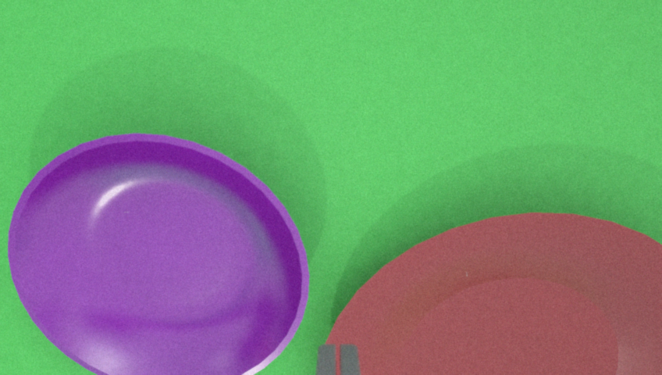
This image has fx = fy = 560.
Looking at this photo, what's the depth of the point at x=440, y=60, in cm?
22cm
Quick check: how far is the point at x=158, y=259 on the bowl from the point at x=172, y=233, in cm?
1.6cm
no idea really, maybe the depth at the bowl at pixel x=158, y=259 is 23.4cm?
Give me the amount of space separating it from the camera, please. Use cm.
25.3cm
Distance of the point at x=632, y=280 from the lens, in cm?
24.3cm
